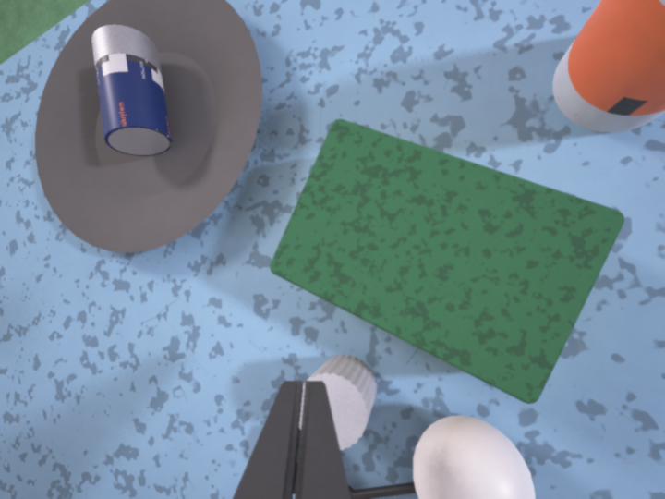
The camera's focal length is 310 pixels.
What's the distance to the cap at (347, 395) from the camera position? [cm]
Approx. 12.6 centimetres

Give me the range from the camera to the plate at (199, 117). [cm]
Approx. 18.8 centimetres

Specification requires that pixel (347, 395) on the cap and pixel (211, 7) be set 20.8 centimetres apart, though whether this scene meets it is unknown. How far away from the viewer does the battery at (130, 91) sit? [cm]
Approx. 16.5 centimetres

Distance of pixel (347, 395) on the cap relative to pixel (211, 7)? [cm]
Approx. 21.8 centimetres

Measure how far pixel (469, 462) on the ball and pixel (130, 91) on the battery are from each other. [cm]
Approx. 22.8 centimetres

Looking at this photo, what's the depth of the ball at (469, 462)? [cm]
Approx. 10.7 centimetres

